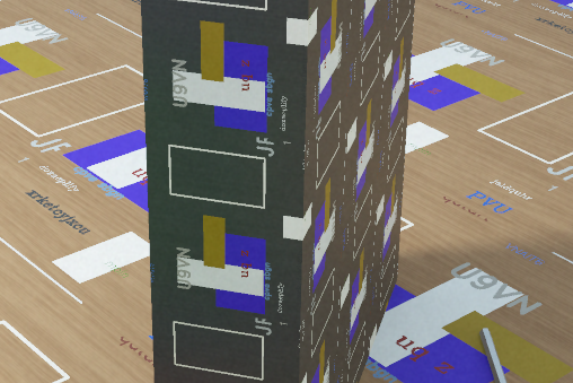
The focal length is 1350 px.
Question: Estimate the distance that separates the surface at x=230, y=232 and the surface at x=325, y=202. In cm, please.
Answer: About 4.2 centimetres apart.

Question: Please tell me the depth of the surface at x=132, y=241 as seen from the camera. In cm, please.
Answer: Looks like 73.5 centimetres.

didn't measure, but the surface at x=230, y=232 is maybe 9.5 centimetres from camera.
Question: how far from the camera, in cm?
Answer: Close to 46.5 centimetres.

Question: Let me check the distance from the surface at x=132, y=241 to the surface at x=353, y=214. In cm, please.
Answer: Looks like 21.8 centimetres.

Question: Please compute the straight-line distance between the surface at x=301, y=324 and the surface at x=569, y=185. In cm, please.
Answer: It's about 36.4 centimetres.

